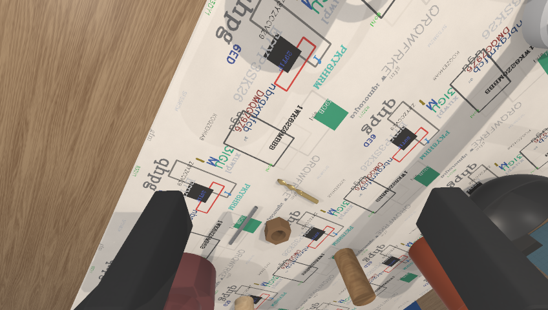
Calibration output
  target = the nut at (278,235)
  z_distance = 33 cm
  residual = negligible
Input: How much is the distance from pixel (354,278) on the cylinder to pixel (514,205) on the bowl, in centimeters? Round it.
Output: 28
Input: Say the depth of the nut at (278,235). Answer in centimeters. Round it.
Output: 33
